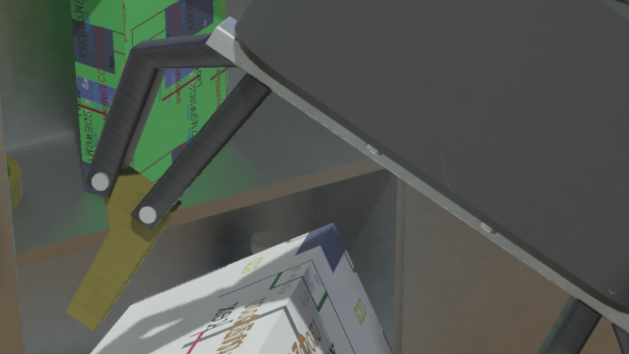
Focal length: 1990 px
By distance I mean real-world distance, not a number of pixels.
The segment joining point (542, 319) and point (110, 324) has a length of 46.1 centimetres.
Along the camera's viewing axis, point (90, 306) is 52.6 centimetres out.
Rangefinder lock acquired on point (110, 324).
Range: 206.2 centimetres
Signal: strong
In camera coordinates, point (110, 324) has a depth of 206.2 centimetres.
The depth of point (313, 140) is 191.8 centimetres.
